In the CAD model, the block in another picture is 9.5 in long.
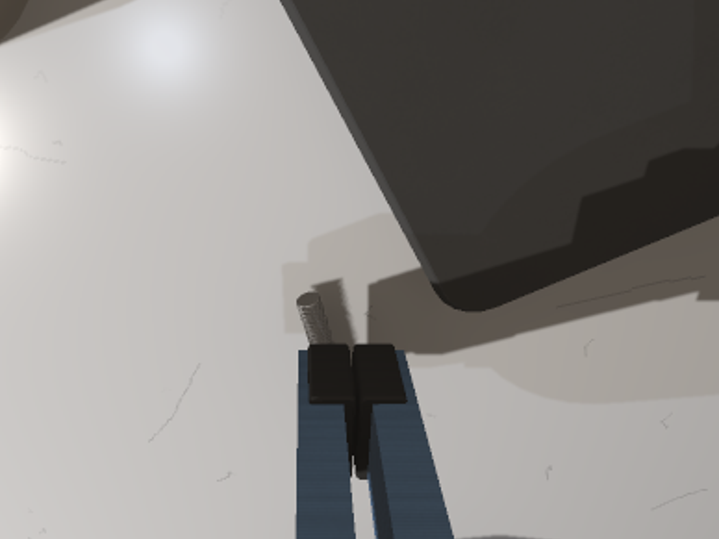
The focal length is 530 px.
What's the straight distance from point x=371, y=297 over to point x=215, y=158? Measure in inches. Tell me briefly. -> About 2 in.
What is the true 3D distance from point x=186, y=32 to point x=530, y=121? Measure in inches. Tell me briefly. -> Approximately 2.6 in.
